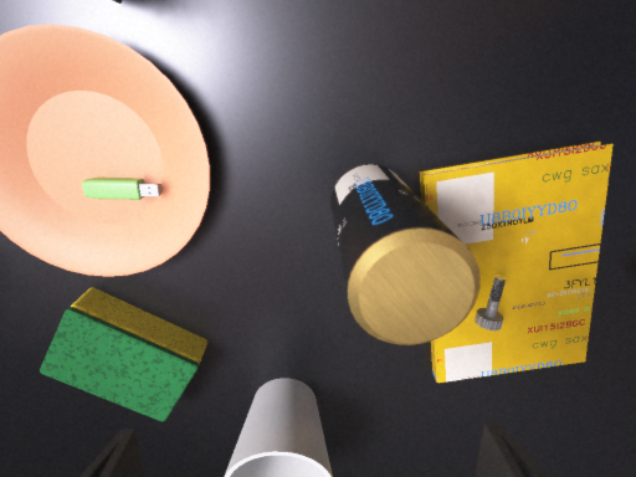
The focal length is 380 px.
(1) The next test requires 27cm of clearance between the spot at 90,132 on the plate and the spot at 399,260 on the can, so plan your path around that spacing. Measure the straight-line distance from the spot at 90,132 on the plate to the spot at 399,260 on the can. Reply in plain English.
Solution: The Euclidean distance from the spot at 90,132 on the plate to the spot at 399,260 on the can measures 22.1cm.
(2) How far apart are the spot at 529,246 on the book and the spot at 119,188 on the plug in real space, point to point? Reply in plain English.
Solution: In the real scene, the spot at 529,246 on the book and the spot at 119,188 on the plug are separated by 28.8cm, point to point.
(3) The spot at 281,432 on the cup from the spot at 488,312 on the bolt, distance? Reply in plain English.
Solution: From the spot at 281,432 on the cup to the spot at 488,312 on the bolt it is 17.5cm.
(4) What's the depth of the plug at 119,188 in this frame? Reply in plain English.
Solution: The distance between the lens and the plug at 119,188 is 24.6cm.
